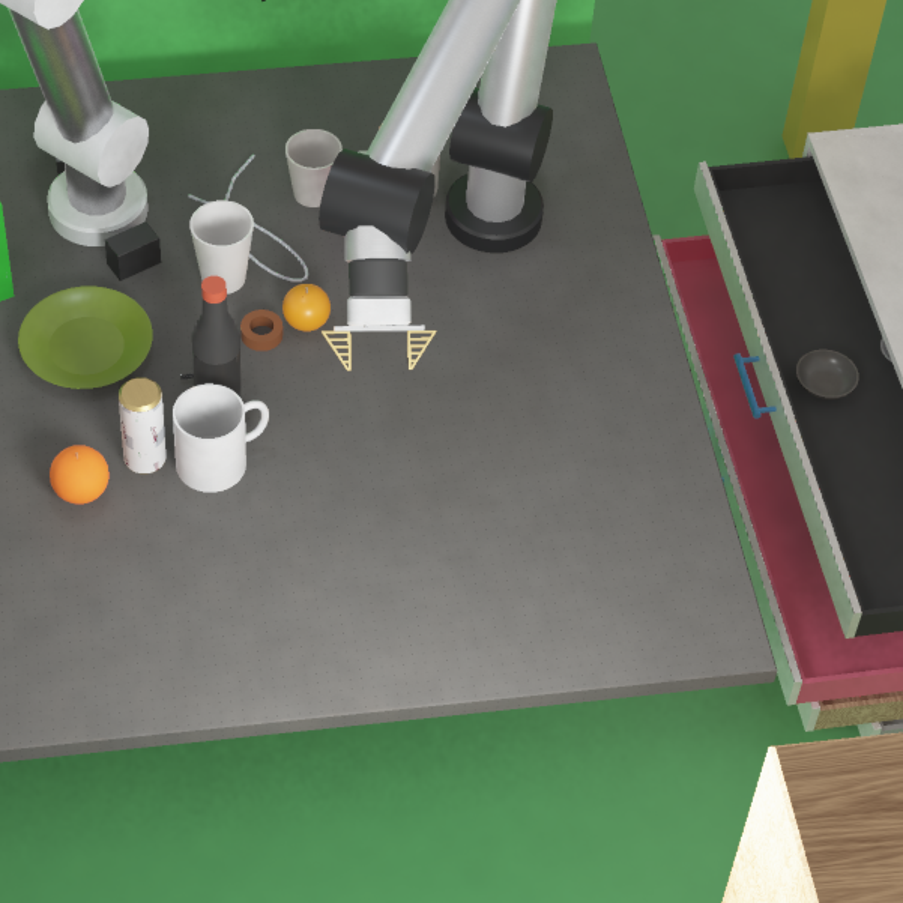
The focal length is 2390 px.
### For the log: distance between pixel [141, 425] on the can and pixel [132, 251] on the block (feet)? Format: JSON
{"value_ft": 1.1}

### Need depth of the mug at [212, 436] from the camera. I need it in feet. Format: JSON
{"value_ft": 9.9}

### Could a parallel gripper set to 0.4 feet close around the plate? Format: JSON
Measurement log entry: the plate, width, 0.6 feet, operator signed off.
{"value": false}

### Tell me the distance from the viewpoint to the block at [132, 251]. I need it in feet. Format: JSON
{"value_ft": 11.1}

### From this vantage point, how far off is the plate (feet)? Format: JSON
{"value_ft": 10.9}

